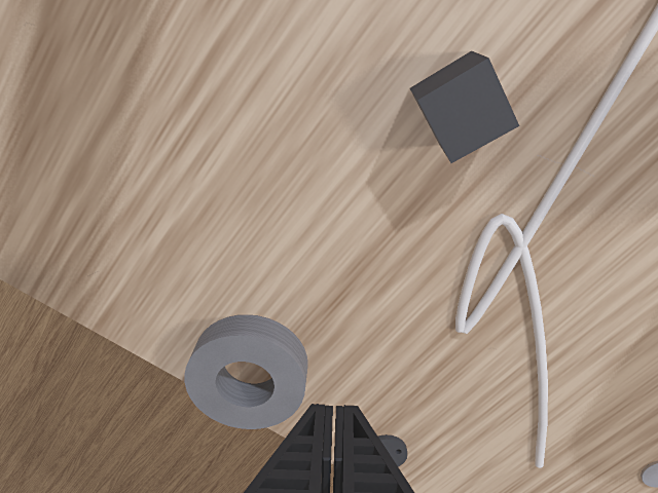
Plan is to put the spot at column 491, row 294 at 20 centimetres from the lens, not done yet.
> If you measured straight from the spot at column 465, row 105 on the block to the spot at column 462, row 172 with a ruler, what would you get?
5 centimetres
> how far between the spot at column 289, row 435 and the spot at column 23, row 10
20 centimetres
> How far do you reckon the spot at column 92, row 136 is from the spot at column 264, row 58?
9 centimetres
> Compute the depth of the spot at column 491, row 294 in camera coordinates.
25 centimetres
